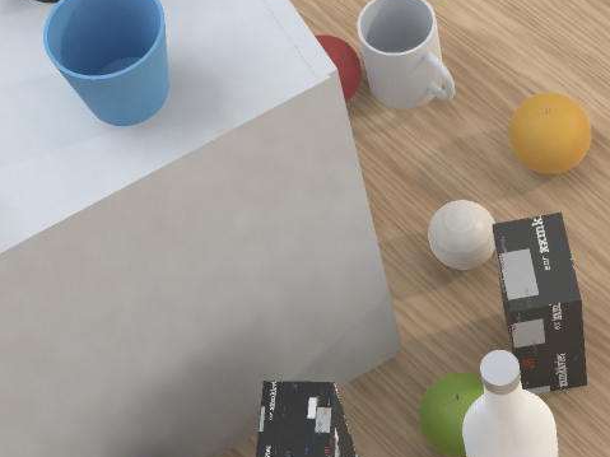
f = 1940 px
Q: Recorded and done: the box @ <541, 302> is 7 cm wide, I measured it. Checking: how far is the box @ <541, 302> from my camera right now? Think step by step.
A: Actual size = 7.0 cm (as stated)
Edges: (503, 310), (580, 297)
Apparent size = √((580 − 503)² + (310 − 297)²) = 78 px
Depth = focal length × actual size / apparent size = 1940 × 7.0 / 78 = 174.1 cm
